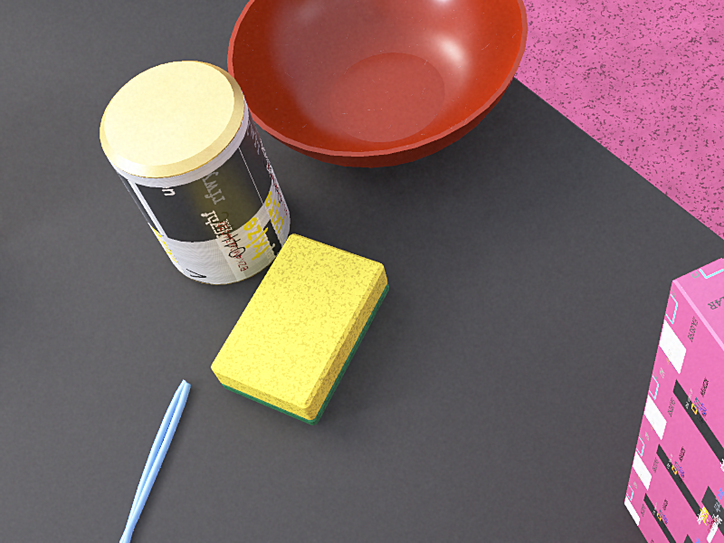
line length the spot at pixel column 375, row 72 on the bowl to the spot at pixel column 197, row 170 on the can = 189 mm.
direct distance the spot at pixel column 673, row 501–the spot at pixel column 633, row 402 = 107 mm.
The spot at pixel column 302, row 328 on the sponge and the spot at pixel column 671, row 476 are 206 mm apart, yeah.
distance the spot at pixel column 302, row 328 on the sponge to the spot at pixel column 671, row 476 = 206 mm.
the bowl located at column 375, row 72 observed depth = 613 mm.
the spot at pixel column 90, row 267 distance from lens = 575 mm.
